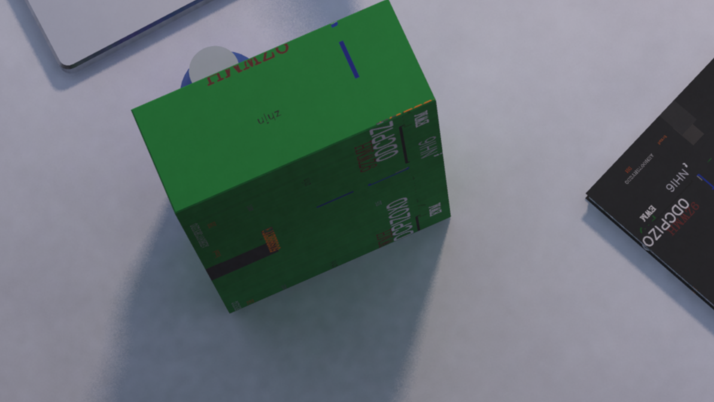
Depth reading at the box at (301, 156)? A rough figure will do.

approximately 1.2 m

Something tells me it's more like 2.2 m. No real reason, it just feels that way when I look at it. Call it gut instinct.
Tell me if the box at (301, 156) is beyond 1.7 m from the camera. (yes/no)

no

